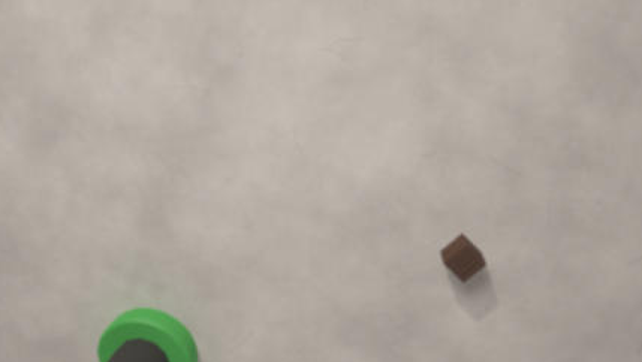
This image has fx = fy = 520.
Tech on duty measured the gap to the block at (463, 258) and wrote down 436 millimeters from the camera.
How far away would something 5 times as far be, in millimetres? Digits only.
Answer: 2180
